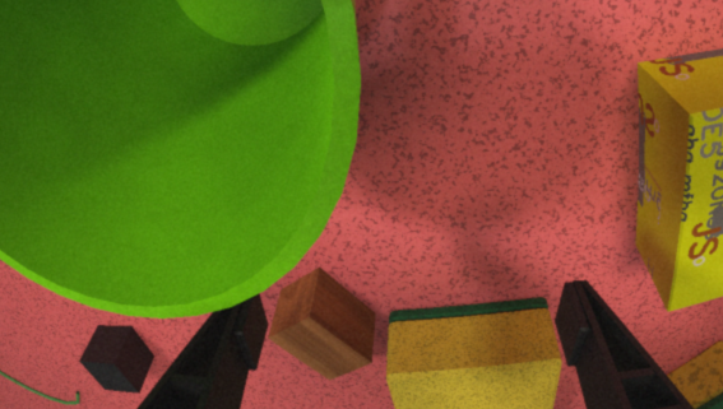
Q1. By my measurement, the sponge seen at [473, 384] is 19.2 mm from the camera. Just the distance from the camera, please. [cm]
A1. It looks closer to 19.2 centimeters, so I'd double-check that 19.2 mm.

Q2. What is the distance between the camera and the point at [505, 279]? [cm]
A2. roughly 20.6 centimeters

